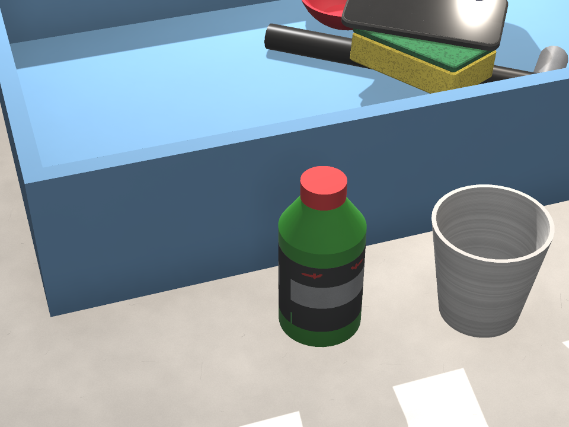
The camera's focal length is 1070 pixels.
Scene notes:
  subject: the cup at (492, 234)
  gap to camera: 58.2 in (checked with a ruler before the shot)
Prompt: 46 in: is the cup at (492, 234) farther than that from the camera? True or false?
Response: True.

